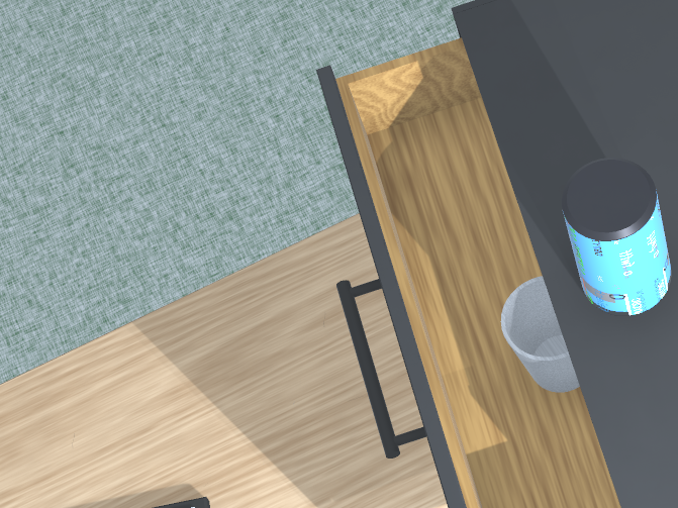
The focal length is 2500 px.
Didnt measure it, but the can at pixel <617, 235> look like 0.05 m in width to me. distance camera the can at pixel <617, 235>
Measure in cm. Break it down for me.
Actual size: about 6.5 cm
Edges: (572, 248), (662, 225)
Size in pixels = sqrt((662 - 572)^2 + (248 - 225)^2) = 93 px
Distance = focal length * actual size / size in pixels = 2500 * 6.5 / 93 = 174.7 cm
